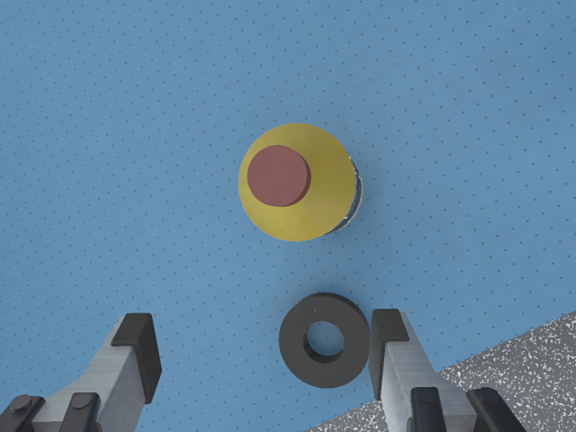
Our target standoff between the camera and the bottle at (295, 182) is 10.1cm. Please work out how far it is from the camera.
About 21.3cm.
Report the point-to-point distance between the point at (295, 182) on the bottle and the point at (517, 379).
About 100cm.
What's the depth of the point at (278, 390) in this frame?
About 36.3cm.
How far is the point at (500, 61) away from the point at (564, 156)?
About 8.3cm.
